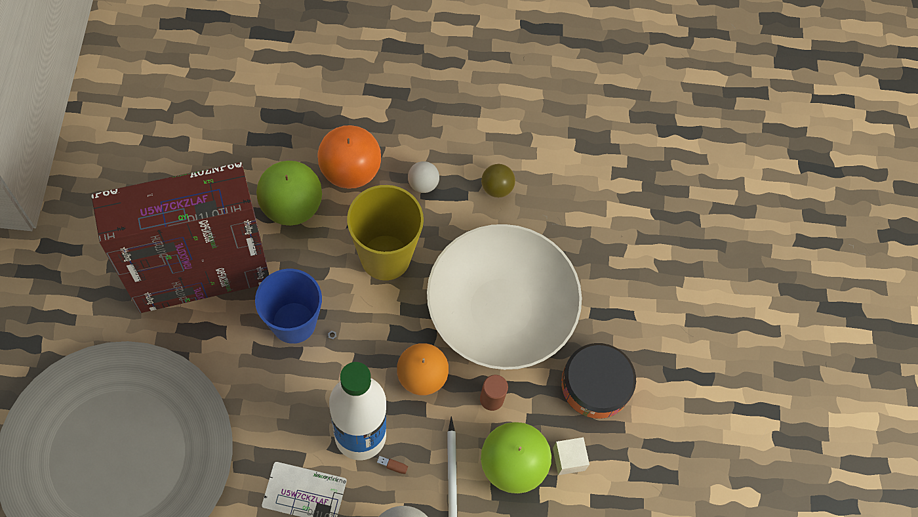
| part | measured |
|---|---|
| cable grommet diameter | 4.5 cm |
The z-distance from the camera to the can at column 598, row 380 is 135.5 cm.
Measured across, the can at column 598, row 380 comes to 8.4 cm.
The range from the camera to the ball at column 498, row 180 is 144.3 cm.
